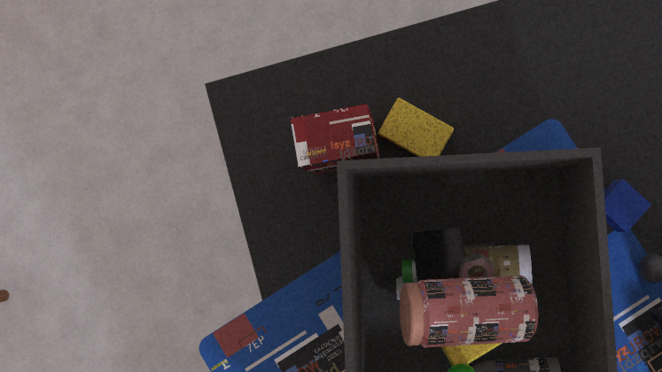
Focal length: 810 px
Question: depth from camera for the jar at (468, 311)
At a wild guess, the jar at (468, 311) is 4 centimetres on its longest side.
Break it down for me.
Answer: Actual size ≈ 15.7 cm
Edge pixels: (399, 315), (537, 306)
Size in the image = √((537 − 399)² + (315 − 306)²) = 138 px
Distance from the camera = focal length × actual size / size in the image = 810 × 15.7 / 138 = 92.2 cm
